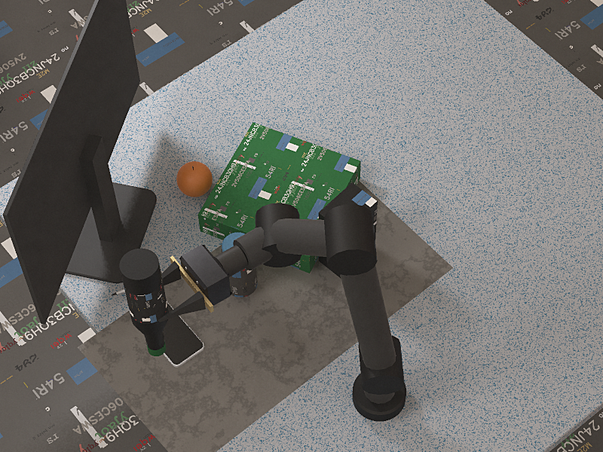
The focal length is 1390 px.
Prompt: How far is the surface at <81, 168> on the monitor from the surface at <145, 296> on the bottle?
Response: Straight line: 1.5 ft.

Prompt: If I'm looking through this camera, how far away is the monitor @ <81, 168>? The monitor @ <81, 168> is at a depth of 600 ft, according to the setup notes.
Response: That 600 ft doesn't fit this picture. I'd estimate 8.2 ft.

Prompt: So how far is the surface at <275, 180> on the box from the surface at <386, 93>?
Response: I'd say 1.2 ft.

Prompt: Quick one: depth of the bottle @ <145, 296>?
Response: I'd say 7 ft.

